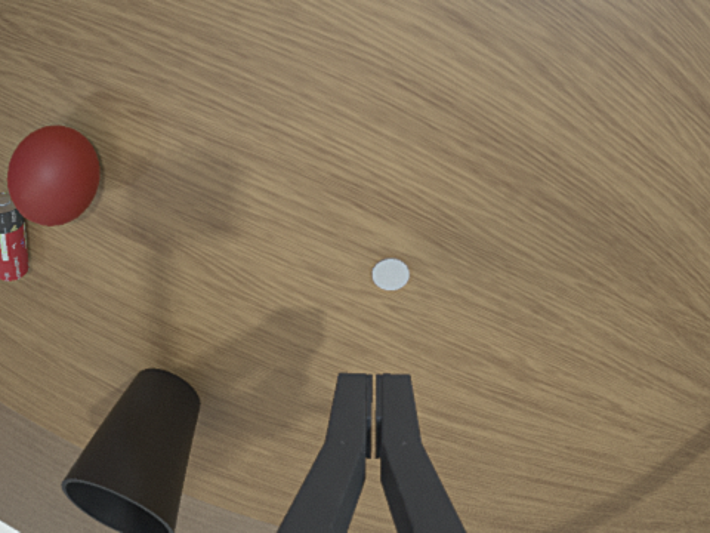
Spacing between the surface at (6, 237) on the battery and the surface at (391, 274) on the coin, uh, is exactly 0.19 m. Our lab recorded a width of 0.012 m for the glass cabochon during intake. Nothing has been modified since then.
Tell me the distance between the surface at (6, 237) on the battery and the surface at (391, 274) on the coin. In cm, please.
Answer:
19cm
